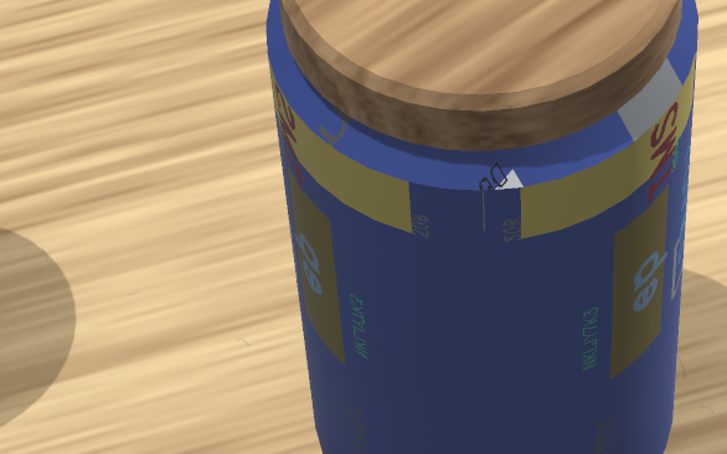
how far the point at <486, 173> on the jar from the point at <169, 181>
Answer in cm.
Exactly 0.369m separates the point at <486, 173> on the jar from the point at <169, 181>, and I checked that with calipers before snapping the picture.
36.9 cm

